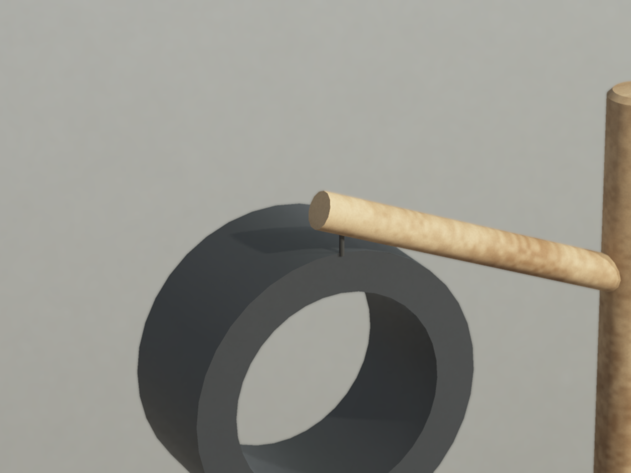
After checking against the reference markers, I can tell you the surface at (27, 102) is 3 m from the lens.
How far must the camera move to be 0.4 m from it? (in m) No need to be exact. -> 2.6 m.
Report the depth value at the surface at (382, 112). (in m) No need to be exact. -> Approximately 3.1 m.
